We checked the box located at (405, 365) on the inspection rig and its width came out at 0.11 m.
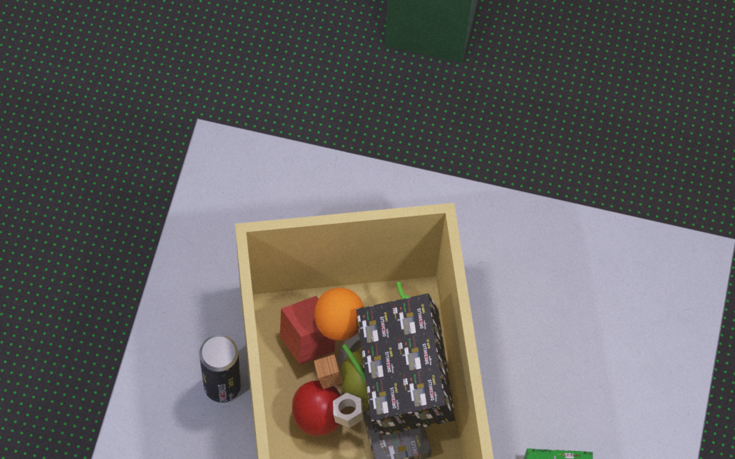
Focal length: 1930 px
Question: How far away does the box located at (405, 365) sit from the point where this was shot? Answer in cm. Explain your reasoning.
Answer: Physical span ≈ 11.0 cm, as given
Endpoints: (364, 370), (446, 358)
Span in pixels = sqrt((446 - 364)^2 + (370 - 358)^2) = 83 px
Depth = focal length * physical span / span in pixels = 1930 * 11.0 / 83 = 255.8 cm
